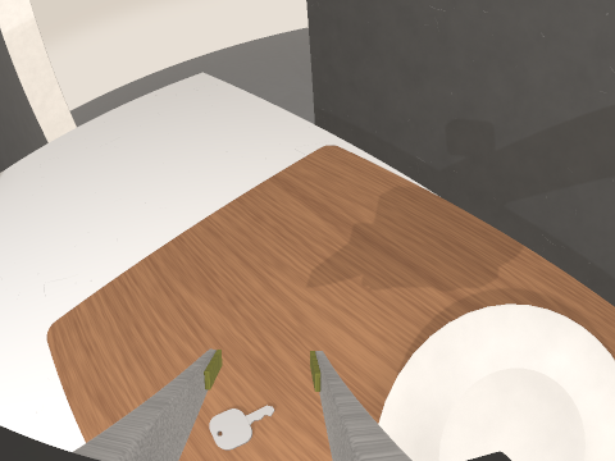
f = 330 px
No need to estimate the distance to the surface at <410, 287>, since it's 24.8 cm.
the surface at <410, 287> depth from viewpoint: 24.8 cm
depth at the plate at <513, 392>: 17.7 cm
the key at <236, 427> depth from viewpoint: 17.8 cm
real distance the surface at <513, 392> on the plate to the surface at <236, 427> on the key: 18.3 cm
